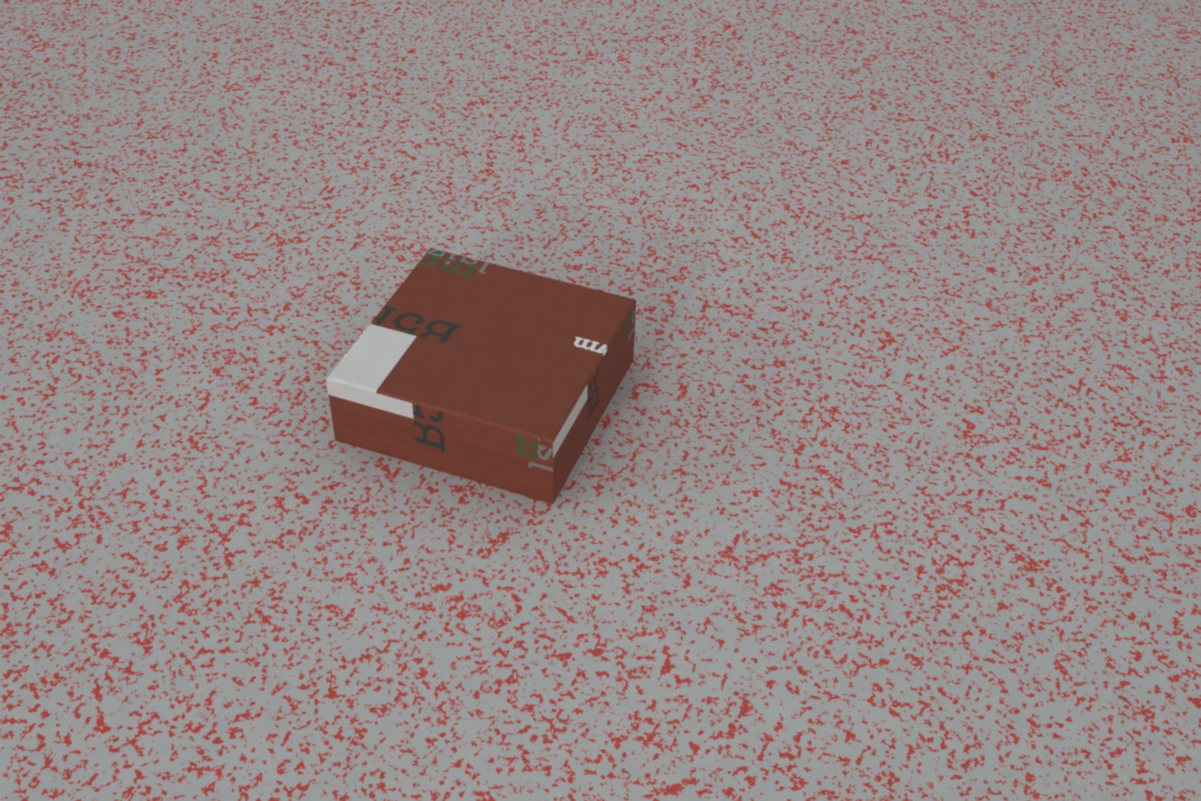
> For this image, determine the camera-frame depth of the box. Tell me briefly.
Roughly 18.2 inches from the viewpoint.
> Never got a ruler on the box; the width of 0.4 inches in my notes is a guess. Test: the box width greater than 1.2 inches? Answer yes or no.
Yes
